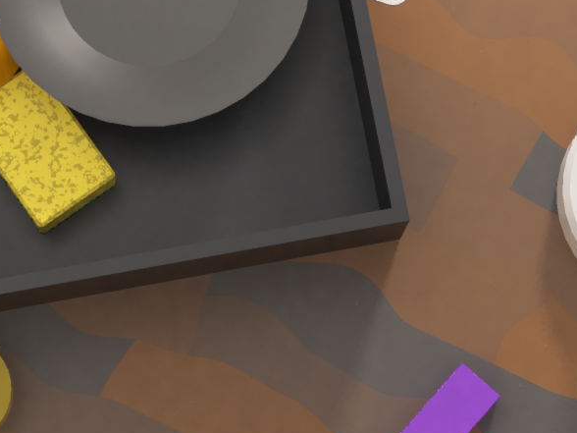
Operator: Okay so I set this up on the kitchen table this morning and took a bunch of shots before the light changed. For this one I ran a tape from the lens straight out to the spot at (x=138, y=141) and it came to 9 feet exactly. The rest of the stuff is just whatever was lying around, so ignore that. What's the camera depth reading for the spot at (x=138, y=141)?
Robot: Depth: 9 feet.
